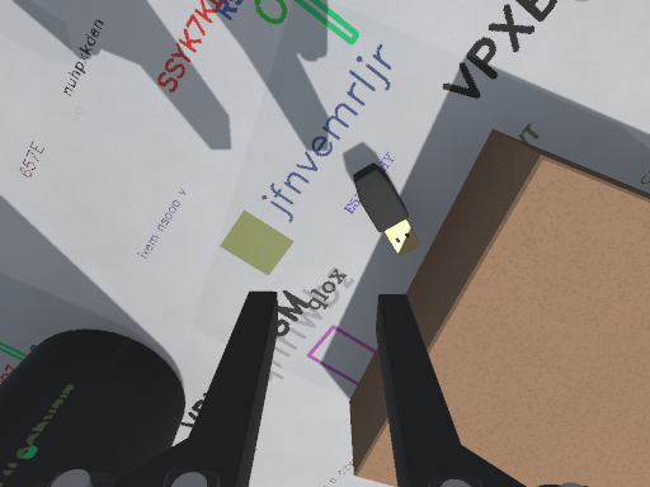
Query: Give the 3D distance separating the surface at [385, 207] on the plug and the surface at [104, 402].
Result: approx. 11 cm
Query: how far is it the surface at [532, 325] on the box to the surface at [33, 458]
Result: approx. 14.4 cm
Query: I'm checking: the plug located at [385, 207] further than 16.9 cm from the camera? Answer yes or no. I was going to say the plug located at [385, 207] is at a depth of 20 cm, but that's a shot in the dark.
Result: no
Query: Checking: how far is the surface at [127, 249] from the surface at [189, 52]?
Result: approx. 7.3 cm
